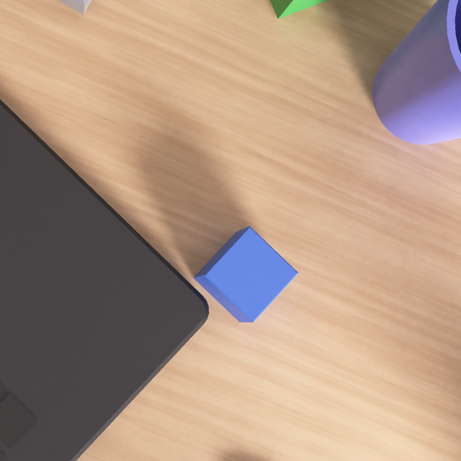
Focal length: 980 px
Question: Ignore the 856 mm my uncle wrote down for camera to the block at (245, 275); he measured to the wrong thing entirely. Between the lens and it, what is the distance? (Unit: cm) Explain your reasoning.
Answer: Actual size ≈ 3.0 cm
Edges: (219, 250), (272, 300)
Size in the image = √((272 − 219)² + (300 − 250)²) = 73 px
Depth = focal length × actual size ÷ size in the image = 980 × 3.0 ÷ 73 = 40.3 cm
